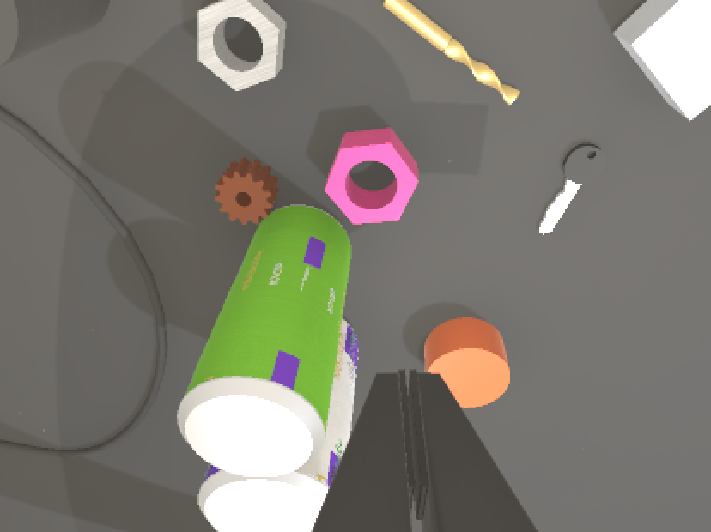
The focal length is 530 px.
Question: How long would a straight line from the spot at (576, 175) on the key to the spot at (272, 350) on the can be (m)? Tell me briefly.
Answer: Close to 0.172 metres.

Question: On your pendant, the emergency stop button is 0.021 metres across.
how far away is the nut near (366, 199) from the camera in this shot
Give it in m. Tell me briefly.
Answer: The camera is 0.269 metres from the nut near (366, 199).

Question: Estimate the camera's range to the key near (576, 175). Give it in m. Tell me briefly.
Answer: I'd say 0.261 metres.

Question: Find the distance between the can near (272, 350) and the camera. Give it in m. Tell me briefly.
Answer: 0.188 metres, roughly.

